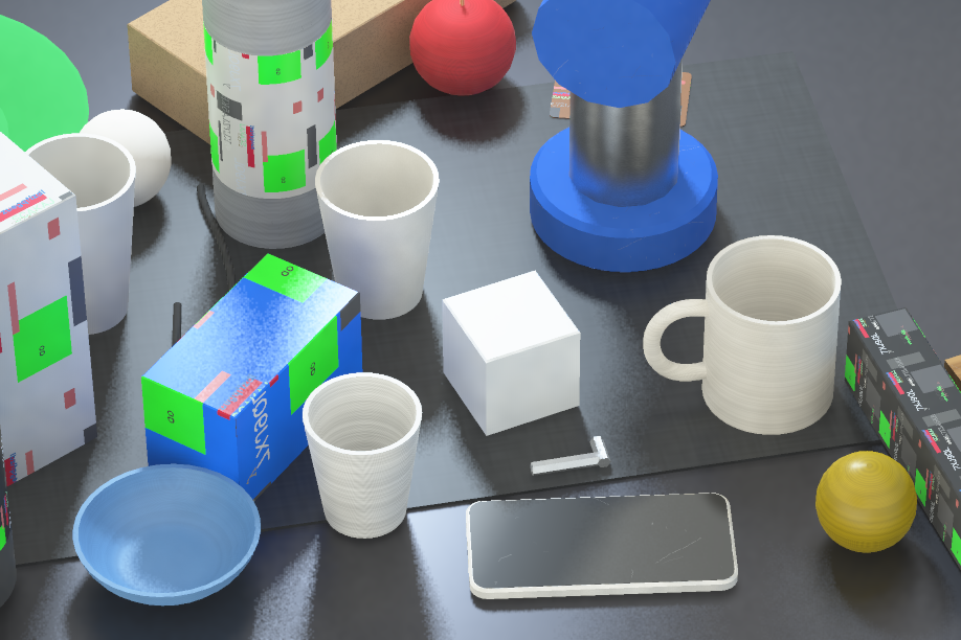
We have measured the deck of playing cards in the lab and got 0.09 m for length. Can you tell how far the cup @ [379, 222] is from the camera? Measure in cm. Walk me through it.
Physical span: about 10.7 cm
Edges: (376, 140), (376, 319)
Span in pixels = 319 - 140 = 179 px
Focal length: about 4230 px
Depth = focal length * physical span / span in pixels = 4230 * 10.7 / 179 = 252.9 cm
